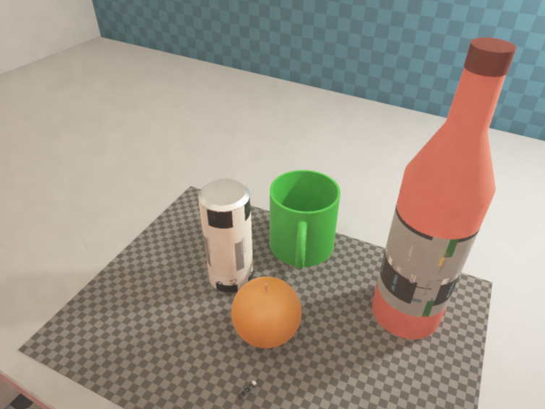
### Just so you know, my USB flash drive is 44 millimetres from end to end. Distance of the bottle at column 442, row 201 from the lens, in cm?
Close to 34.5cm.

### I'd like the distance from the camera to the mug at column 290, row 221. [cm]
Roughly 49.8cm.

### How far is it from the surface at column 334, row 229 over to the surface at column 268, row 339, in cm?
Close to 17.3cm.

